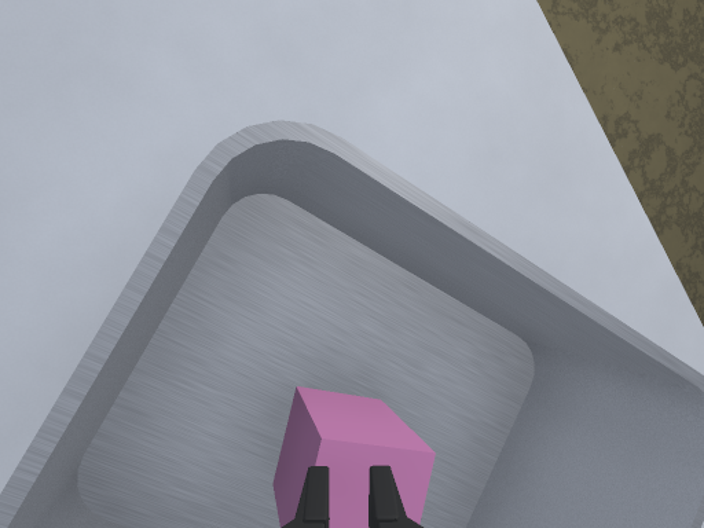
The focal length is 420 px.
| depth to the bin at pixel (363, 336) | 7 inches |
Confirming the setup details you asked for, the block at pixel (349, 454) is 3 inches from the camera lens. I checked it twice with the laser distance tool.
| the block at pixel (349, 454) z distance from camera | 3 inches |
